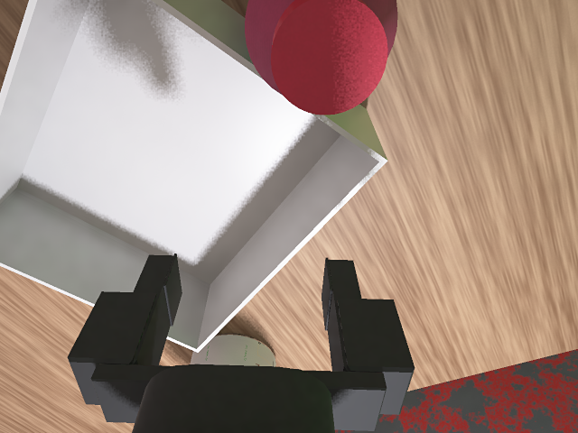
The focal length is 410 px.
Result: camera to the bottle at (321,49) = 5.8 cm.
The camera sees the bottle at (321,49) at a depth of 5.8 cm.
